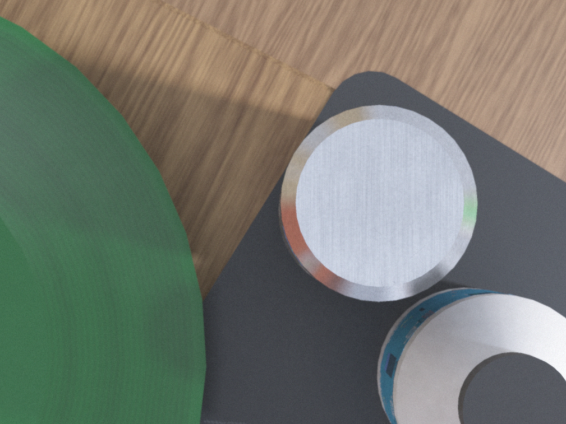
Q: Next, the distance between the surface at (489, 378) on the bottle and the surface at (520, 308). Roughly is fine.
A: 4 cm
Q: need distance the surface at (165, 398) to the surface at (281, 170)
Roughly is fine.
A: 9 cm
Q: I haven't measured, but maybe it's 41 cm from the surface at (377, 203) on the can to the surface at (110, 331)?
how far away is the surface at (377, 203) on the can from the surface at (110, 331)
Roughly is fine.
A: 15 cm
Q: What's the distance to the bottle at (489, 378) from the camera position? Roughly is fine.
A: 49 cm
